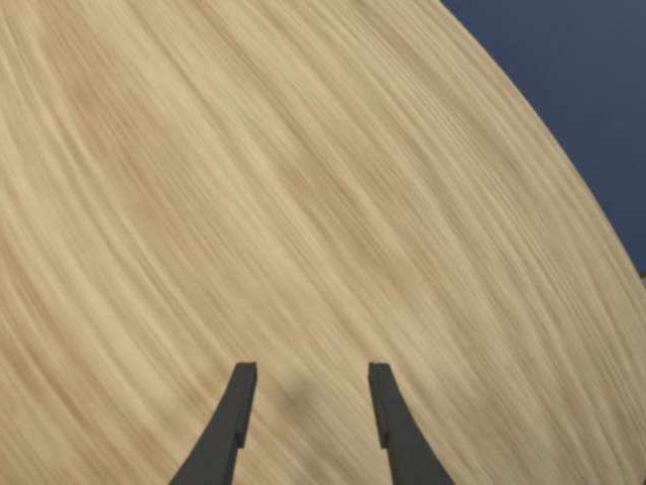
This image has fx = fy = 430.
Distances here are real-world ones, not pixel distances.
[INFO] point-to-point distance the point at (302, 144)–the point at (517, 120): 153 mm
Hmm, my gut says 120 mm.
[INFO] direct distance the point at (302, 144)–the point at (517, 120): 153 mm
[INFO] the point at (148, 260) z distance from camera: 136 mm
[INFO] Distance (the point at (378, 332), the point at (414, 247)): 42 mm
